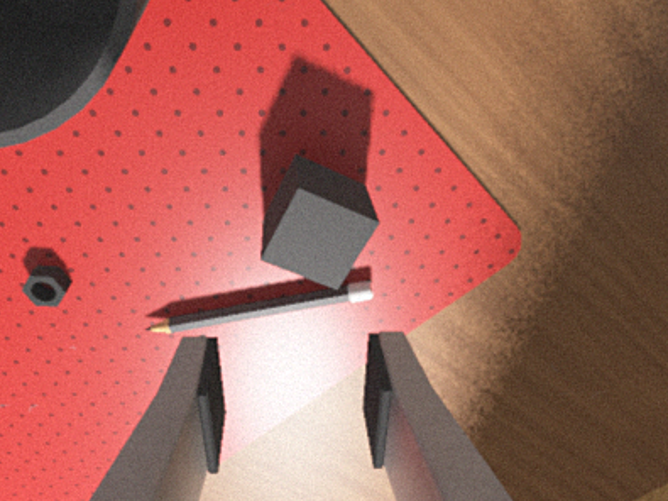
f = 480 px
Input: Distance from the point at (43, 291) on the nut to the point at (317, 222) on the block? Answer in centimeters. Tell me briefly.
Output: Around 13.1 centimeters.
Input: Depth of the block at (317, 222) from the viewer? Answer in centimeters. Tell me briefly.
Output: Looks like 16.5 centimeters.
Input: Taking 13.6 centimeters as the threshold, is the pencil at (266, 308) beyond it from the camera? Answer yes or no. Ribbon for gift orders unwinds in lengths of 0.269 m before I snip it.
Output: yes
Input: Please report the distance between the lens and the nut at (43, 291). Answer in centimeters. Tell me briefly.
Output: It's about 20.2 centimeters away.
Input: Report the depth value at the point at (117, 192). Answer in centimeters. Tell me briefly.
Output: I'd say 18.4 centimeters.
